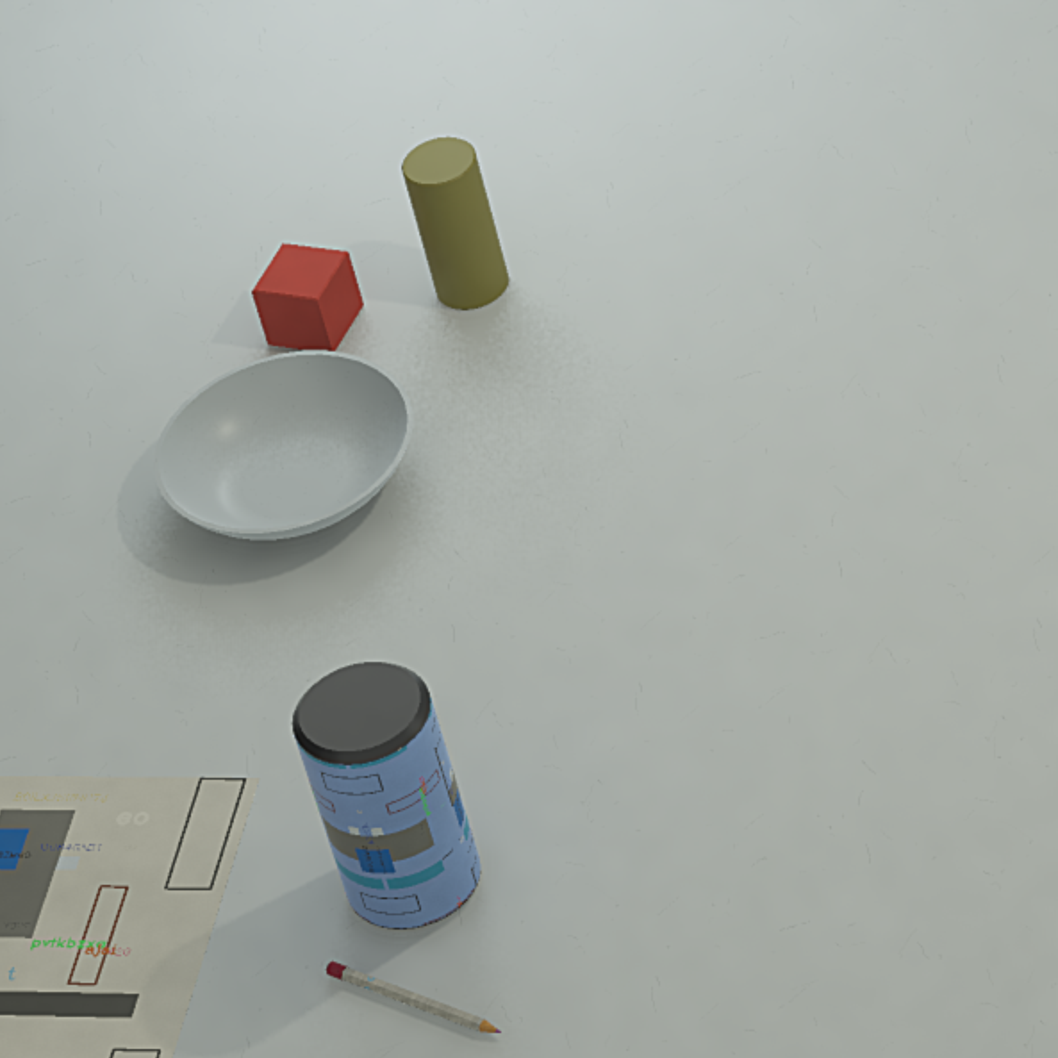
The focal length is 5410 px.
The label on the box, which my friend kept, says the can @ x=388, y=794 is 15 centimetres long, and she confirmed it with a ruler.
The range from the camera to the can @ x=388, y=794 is 285 centimetres.
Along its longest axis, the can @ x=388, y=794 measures 15 centimetres.
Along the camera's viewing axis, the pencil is 288 centimetres out.
